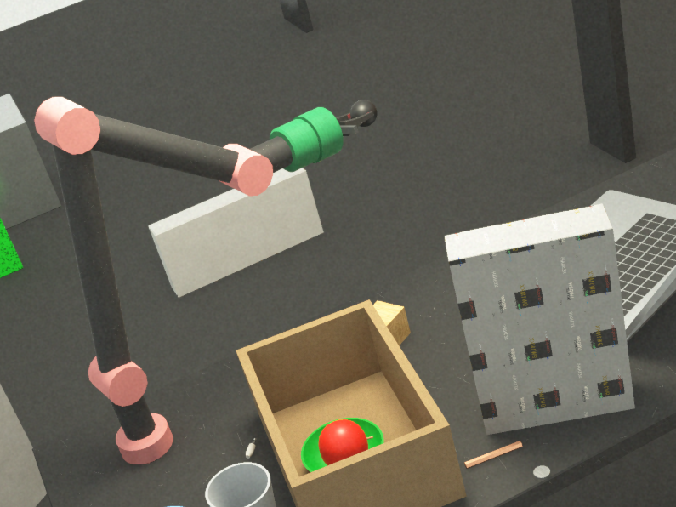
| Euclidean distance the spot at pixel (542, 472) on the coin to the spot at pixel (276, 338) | 40cm |
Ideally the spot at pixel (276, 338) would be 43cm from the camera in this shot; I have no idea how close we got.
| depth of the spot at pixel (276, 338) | 157cm |
